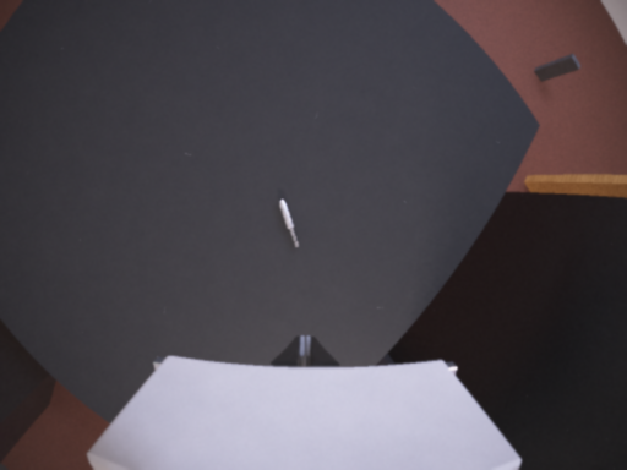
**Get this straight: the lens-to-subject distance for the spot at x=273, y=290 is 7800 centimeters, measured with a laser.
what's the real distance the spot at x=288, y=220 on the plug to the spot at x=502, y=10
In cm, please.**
about 198.1 centimeters

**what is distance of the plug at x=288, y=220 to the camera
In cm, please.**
about 39.2 centimeters

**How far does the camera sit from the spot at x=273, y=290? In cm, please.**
It looks closer to 41.3 centimeters, so I'd double-check that 7800 centimeters.

